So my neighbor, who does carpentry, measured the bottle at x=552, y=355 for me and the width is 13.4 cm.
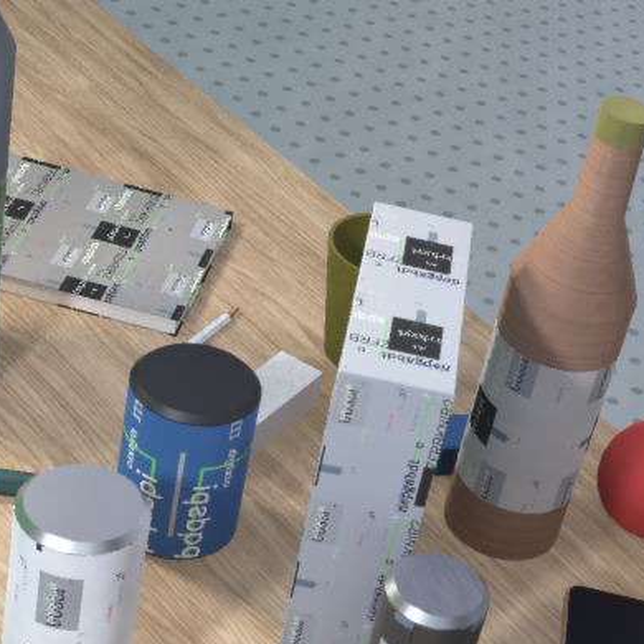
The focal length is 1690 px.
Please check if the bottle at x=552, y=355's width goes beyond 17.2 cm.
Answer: No
